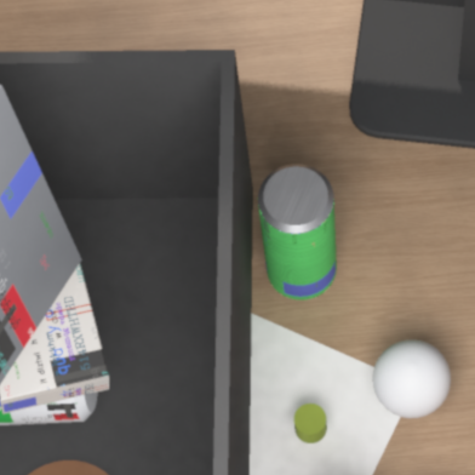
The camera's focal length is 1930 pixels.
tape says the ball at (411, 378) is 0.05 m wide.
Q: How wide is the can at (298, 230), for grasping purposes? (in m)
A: Approx. 0.05 m.
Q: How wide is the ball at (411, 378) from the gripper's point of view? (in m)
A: 0.05 m.
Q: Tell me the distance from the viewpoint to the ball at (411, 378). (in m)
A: Approx. 1.25 m.
